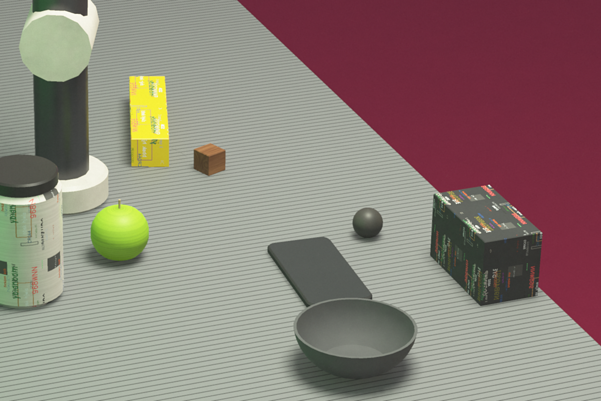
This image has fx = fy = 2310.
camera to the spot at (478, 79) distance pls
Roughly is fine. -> 505 cm
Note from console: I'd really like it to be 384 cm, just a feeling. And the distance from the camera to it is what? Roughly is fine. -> 505 cm
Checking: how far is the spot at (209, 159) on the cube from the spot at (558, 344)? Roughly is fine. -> 53 cm
